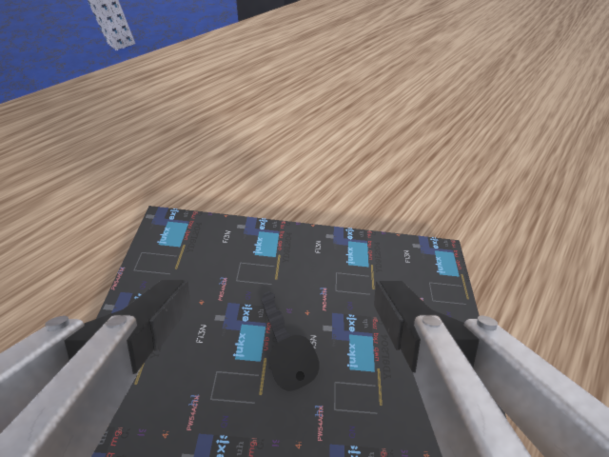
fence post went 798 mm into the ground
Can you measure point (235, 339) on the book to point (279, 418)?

Roughly 40 mm.

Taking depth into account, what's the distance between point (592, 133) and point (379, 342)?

Just about 333 mm.

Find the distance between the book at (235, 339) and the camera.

The book at (235, 339) sits about 136 mm away.

